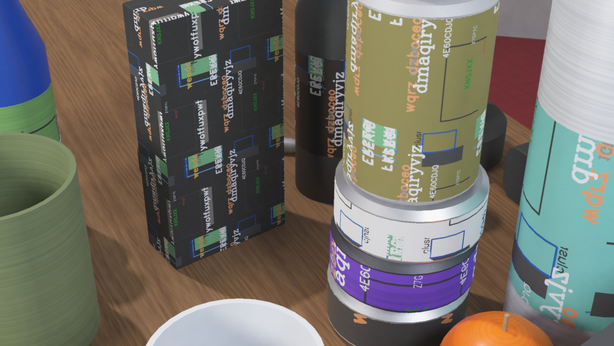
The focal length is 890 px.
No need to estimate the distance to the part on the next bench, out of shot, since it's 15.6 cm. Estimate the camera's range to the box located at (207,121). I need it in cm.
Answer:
~54.6 centimeters
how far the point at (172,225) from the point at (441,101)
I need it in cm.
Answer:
~21.4 centimeters
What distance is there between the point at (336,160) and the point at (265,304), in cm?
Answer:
~22.1 centimeters
